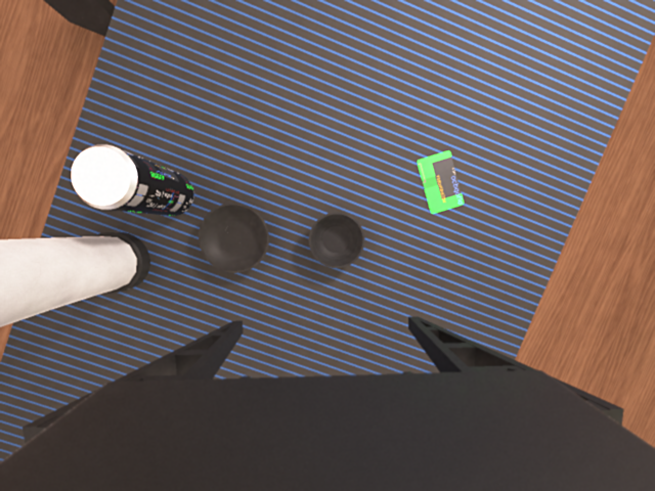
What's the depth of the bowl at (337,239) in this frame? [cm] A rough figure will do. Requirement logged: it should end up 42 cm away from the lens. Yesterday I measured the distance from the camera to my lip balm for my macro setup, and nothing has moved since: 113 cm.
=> 38
